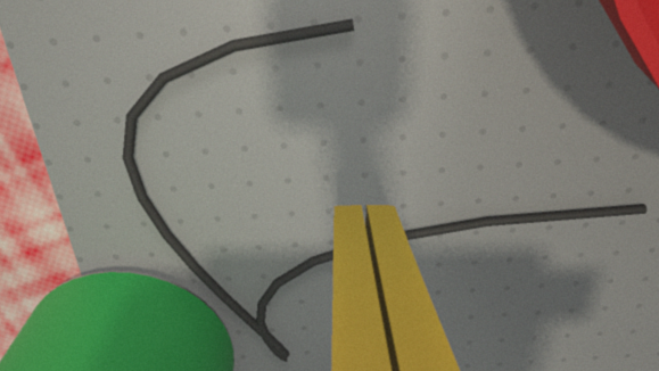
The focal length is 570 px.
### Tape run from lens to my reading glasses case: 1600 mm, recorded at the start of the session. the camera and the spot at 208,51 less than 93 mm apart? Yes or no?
no

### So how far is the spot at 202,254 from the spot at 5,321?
approx. 71 mm

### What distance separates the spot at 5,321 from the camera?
approx. 183 mm

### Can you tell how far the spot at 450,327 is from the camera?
approx. 188 mm

